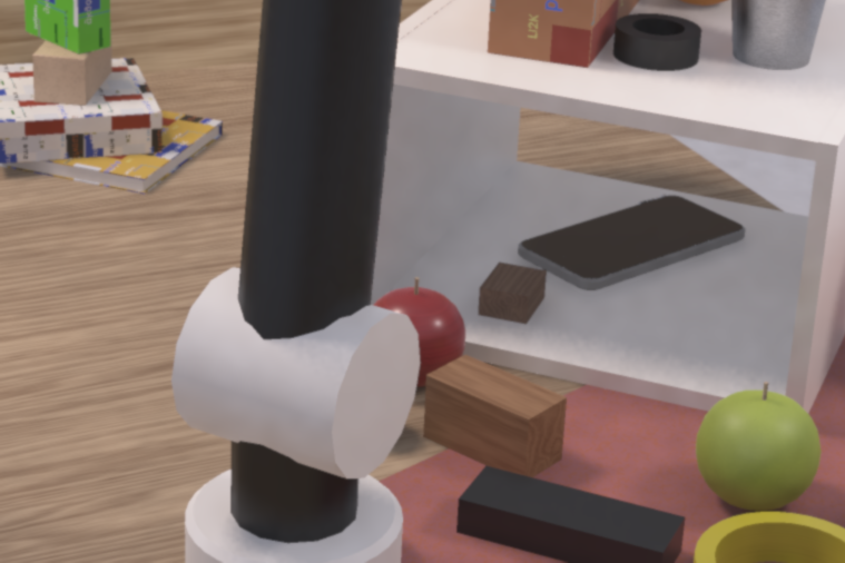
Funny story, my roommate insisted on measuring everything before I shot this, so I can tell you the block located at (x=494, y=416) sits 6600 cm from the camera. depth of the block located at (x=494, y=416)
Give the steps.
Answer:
6600 cm can't be right, so I'll go by the picture.
Physical size: about 8.3 cm
Endpoints: (426, 389), (562, 446)
Apparent size = sqrt((562 - 426)^2 + (446 - 389)^2) = 147 px
Focal length: about 2060 px
Distance from the camera = focal length * physical size / apparent size = 2060 * 8.3 / 147 = 116.3 cm
